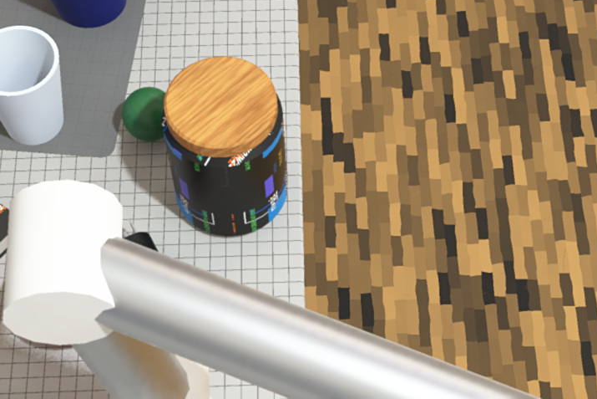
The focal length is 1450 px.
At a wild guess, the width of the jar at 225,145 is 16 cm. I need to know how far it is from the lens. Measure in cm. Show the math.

True size ≈ 8.3 cm
Opposite edges: (167, 150), (284, 142)
Size in pixels = √((284 - 167)² + (150 - 142)²) = 117 px
Depth = focal length · true size / size in pixels = 1450 · 8.3 / 117 = 102.9 cm
